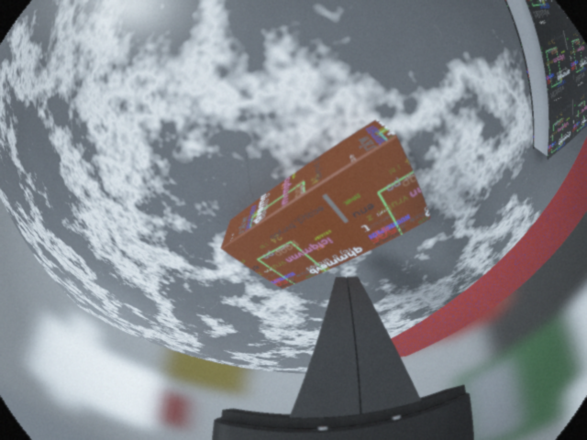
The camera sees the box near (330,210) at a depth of 10.7 cm.
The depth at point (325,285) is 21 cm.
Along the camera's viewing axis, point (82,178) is 12.4 cm out.
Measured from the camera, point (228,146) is 11.5 cm away.
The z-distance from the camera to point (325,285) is 21 cm.
